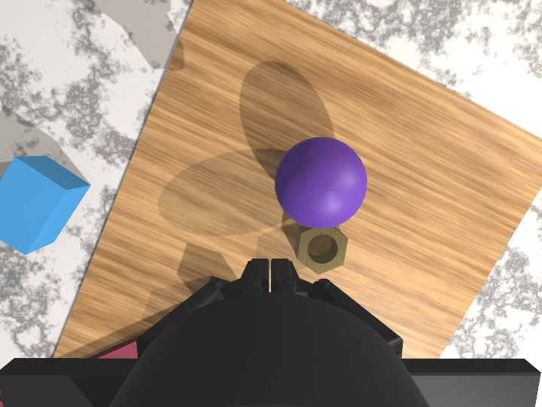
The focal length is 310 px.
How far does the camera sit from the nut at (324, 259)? Looks like 26.3cm.
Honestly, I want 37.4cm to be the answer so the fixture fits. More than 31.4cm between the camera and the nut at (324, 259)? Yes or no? no
